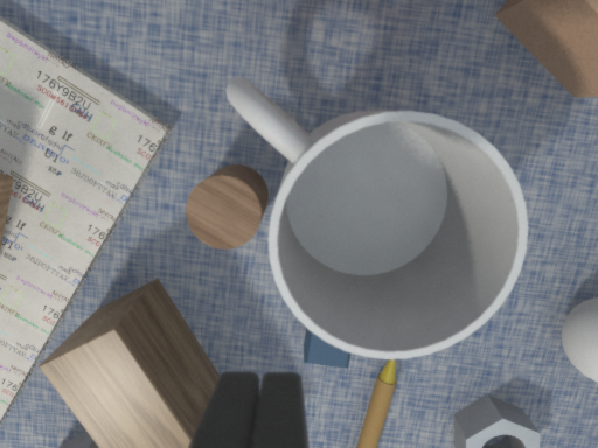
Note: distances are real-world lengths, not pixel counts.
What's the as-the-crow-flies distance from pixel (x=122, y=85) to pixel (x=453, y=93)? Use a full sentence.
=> As the crow flies, pixel (x=122, y=85) to pixel (x=453, y=93) is 6.2 inches.
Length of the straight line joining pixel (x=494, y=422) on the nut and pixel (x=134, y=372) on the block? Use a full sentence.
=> Measured point to point, pixel (x=494, y=422) on the nut and pixel (x=134, y=372) on the block are 7.2 inches apart.
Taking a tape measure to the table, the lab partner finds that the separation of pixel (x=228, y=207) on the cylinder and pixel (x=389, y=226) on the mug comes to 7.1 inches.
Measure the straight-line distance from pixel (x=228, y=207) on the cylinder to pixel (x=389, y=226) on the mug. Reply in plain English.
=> Straight-line distance, pixel (x=228, y=207) on the cylinder to pixel (x=389, y=226) on the mug: 7.1 inches.
